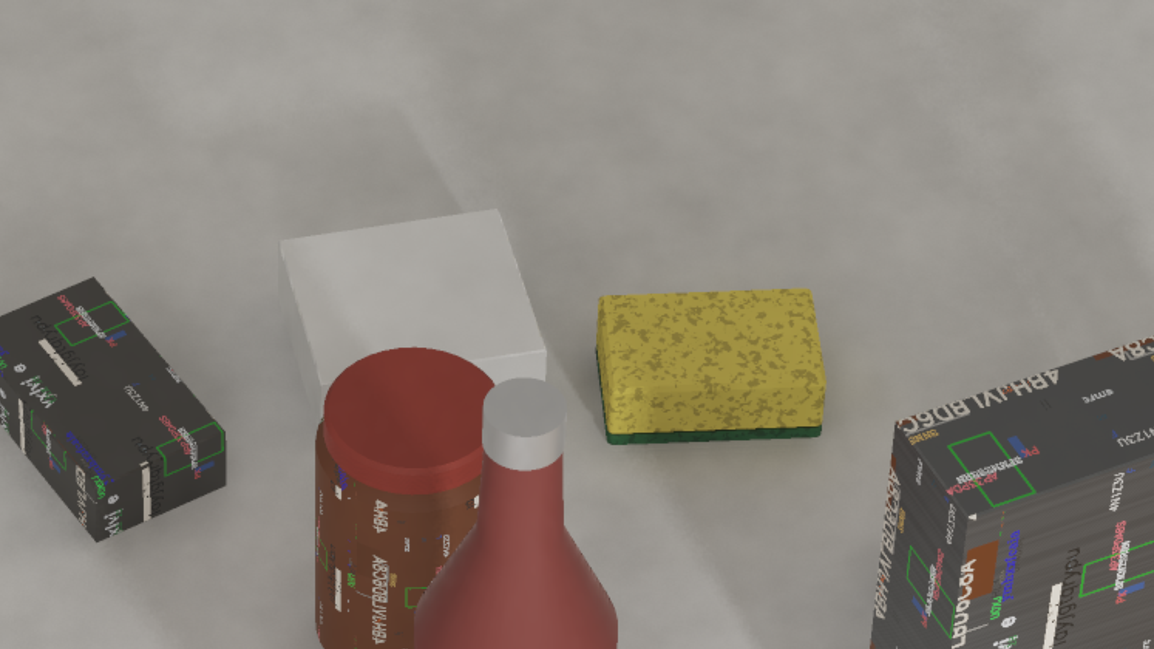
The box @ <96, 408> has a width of 0.07 metres.
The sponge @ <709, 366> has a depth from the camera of 2.36 metres.
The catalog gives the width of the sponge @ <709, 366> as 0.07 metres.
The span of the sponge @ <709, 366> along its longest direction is 0.1 metres.
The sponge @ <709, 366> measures 0.07 metres across.
